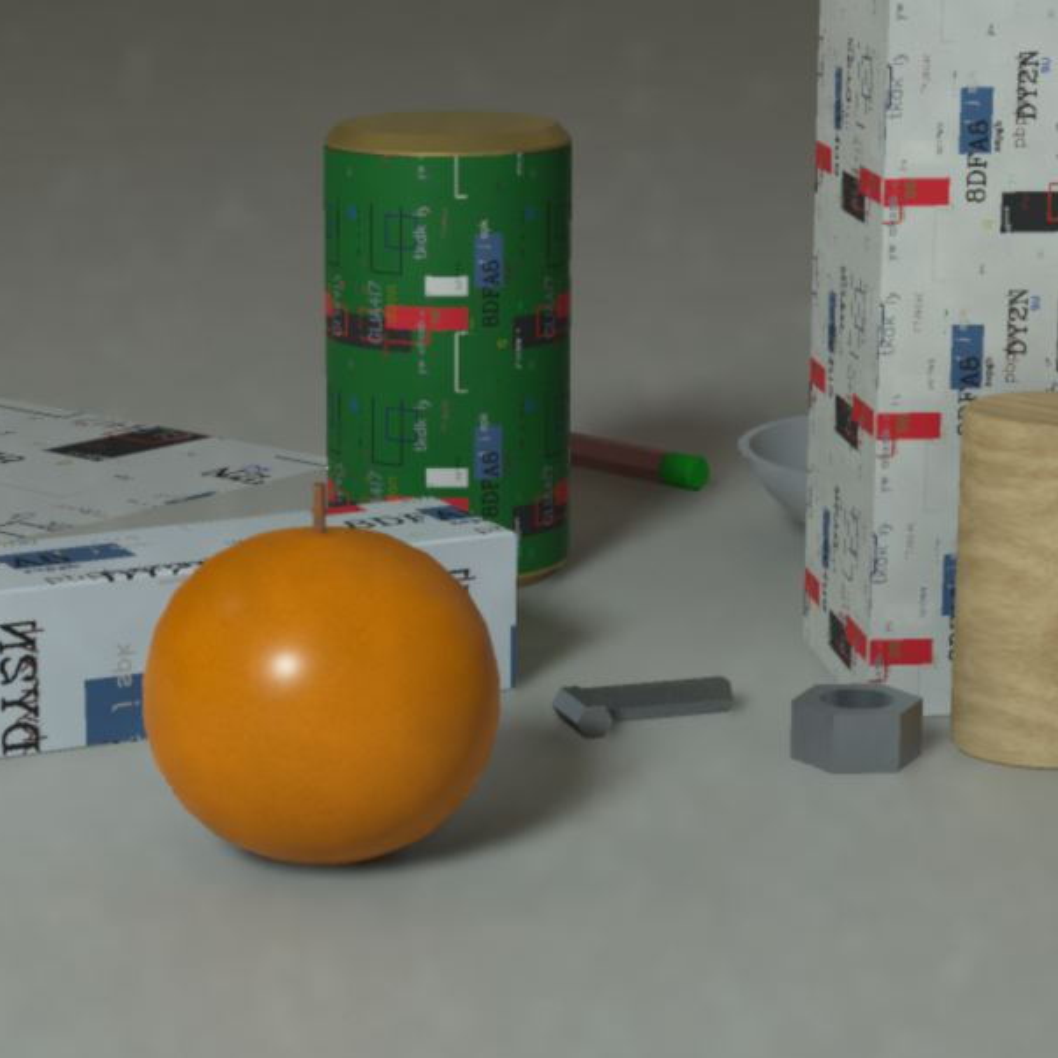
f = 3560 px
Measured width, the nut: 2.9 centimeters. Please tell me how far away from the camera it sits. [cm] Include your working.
True size = 2.9 cm (your figure)
Opposite edges: (792, 728), (922, 728)
Apparent size = 922 − 792 = 130 px
Distance = focal length × true size / apparent size = 3560 × 2.9 / 130 = 79.4 cm
